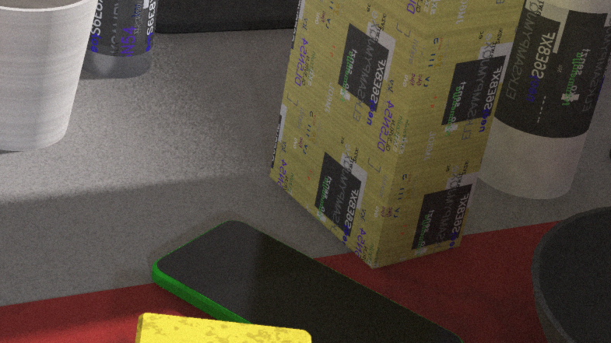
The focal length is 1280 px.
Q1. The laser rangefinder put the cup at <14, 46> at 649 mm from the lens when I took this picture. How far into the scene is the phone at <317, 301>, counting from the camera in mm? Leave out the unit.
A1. 598

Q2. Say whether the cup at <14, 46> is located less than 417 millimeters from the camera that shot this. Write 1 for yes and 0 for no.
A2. 0

